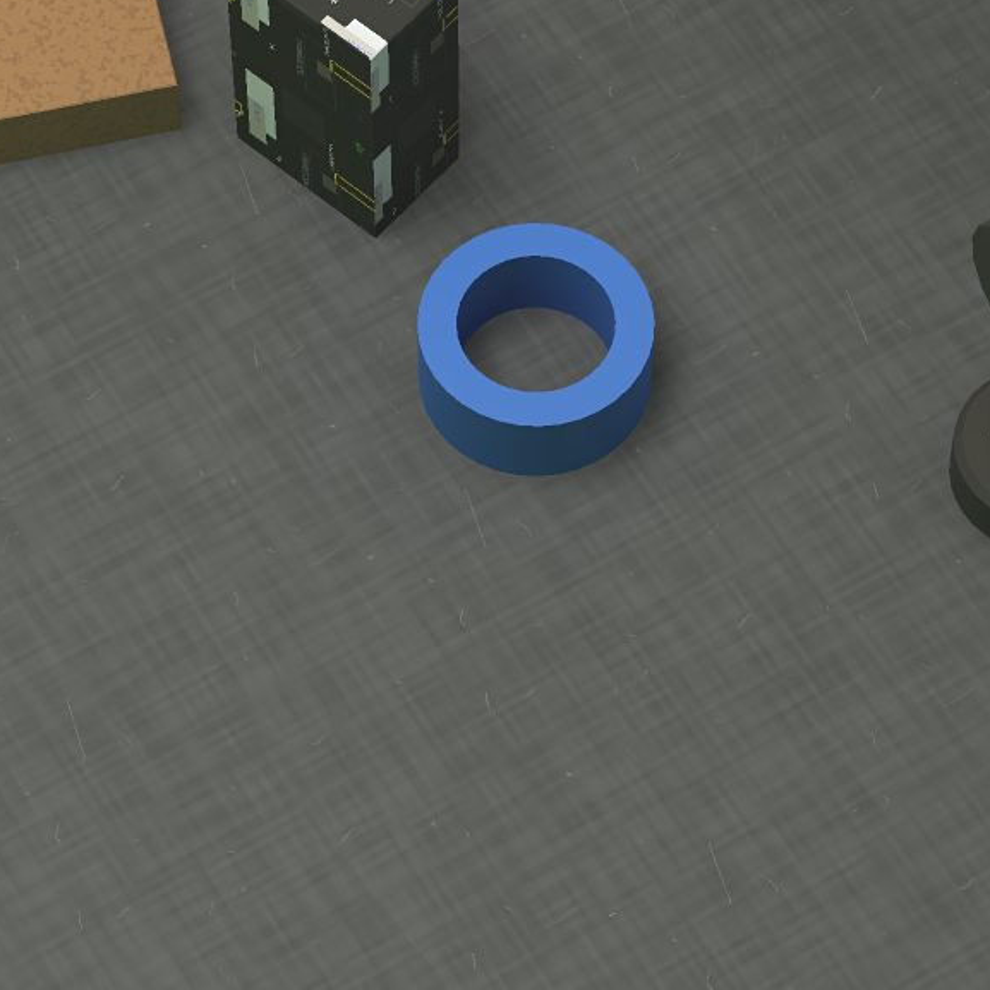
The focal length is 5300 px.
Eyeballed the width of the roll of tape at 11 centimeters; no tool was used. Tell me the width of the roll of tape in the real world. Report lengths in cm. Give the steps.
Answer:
Depth ≈ 251.8 cm
Edge pixels: (417, 350), (652, 350)
Apparent span = 652 - 417 = 235 px
Actual span = depth * apparent span / focal length = 251.8 * 235 / 5300 = 11.2 cm
